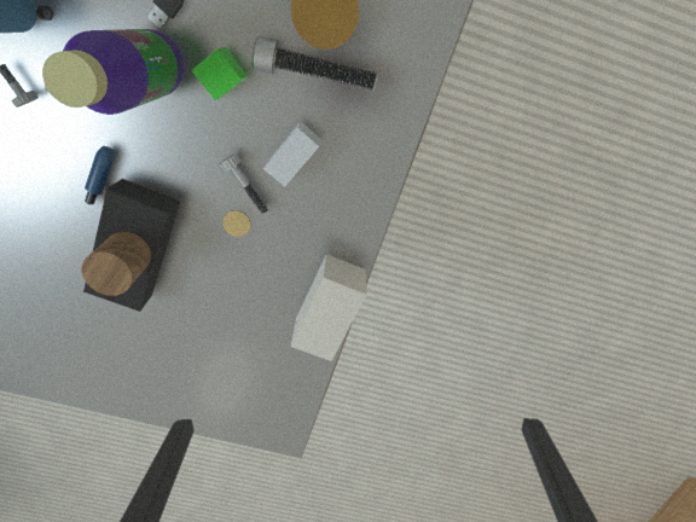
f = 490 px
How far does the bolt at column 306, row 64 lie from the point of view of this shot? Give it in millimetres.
375 millimeters

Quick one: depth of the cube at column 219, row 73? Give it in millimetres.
371 millimeters

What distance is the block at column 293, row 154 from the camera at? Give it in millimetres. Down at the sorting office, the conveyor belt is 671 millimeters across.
395 millimeters

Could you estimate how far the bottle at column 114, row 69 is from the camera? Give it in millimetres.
297 millimeters

